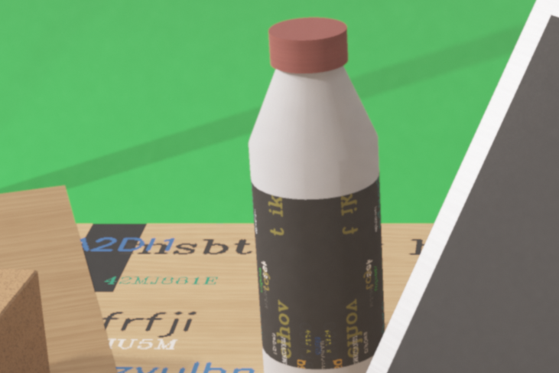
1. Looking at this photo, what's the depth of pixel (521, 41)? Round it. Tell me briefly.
The camera sees pixel (521, 41) at a depth of 0.54 m.
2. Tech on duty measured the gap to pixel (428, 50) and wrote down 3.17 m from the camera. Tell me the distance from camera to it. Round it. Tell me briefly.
The z-distance from the camera to pixel (428, 50) is 3.17 m.
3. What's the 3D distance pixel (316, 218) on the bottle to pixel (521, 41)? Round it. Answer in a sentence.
A string stretched from pixel (316, 218) on the bottle to pixel (521, 41) would measure 0.14 m.
